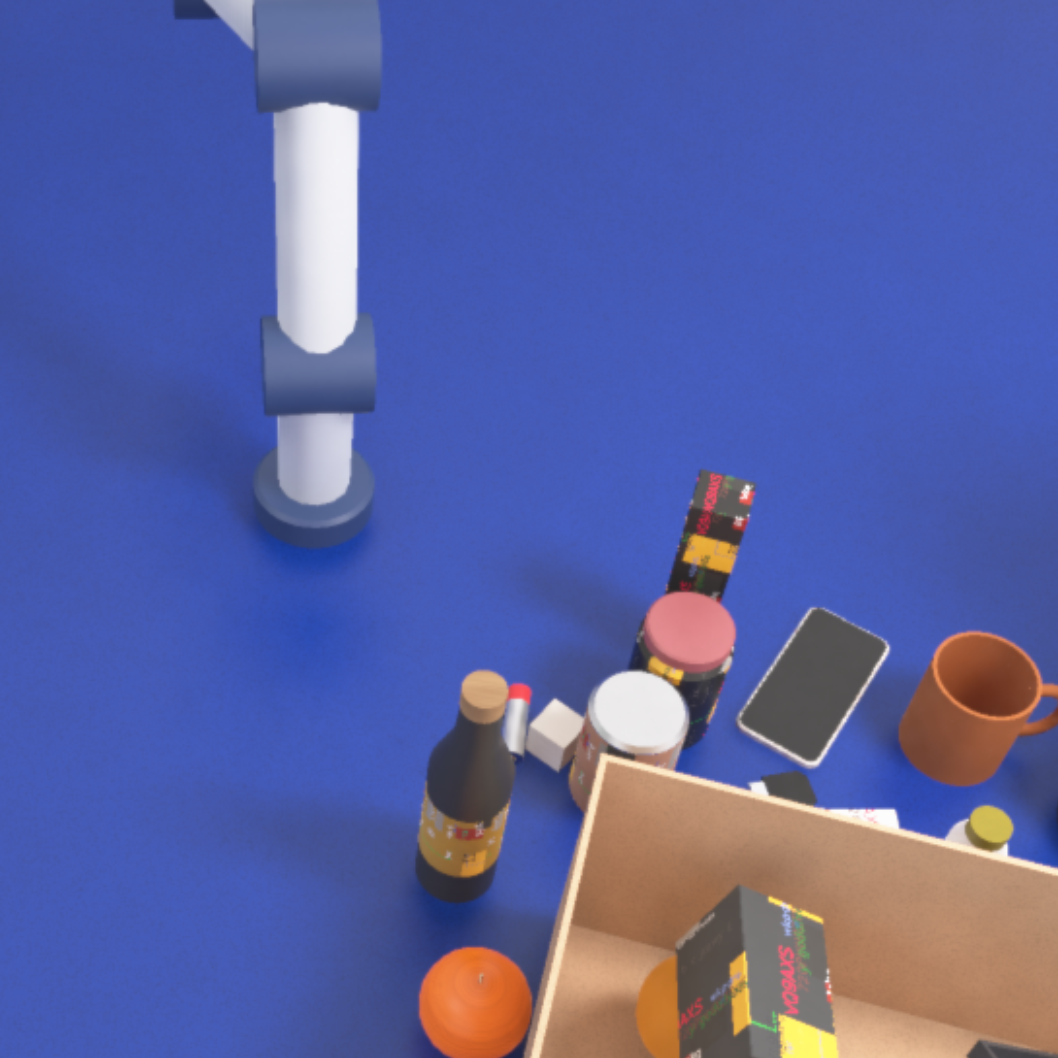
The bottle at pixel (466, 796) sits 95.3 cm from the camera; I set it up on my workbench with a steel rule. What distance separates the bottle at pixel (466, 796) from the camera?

The camera is 95.3 cm from the bottle at pixel (466, 796).

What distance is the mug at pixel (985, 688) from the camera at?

The depth is 113.4 cm.

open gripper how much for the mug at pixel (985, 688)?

10 cm wide.

